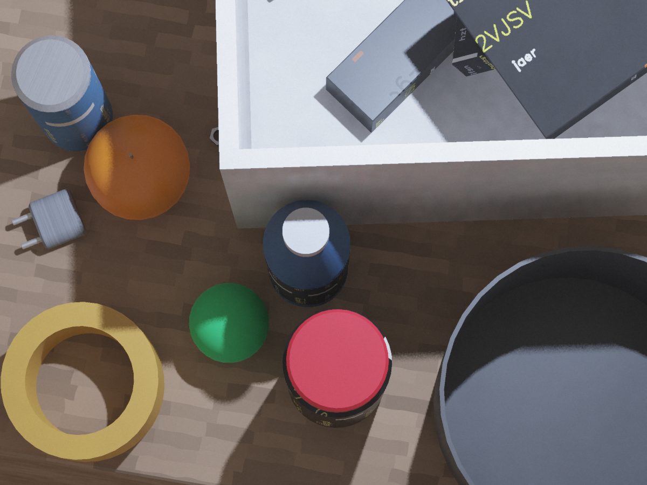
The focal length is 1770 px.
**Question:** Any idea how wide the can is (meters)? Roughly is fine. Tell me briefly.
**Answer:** My estimate is 0.05 m.

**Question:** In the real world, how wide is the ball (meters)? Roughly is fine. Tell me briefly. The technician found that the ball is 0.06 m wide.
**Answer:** 0.06 m, as you mentioned.

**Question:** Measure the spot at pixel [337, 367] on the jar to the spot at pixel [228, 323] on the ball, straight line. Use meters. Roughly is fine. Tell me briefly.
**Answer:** I get 0.14 m.

